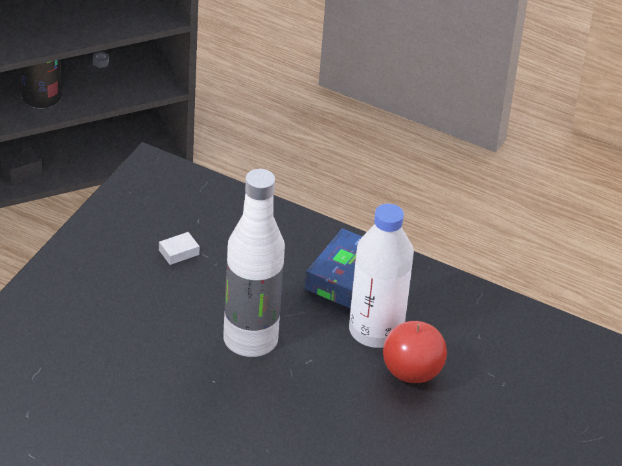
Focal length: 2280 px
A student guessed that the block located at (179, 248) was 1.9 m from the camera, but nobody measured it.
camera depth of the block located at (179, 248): 2.6 m
